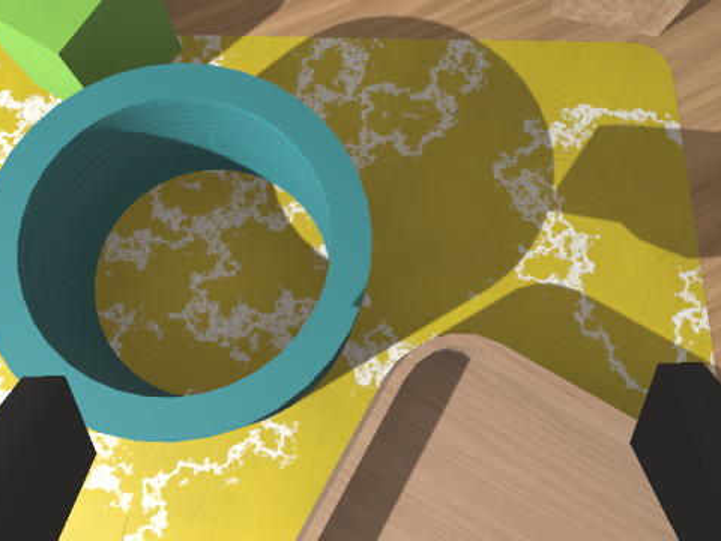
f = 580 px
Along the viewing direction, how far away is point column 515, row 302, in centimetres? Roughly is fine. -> 19 centimeters
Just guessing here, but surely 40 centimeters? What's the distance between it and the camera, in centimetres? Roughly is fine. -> 19 centimeters
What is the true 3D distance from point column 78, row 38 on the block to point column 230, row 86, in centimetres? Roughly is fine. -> 5 centimeters
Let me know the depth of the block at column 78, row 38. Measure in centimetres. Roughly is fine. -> 16 centimeters
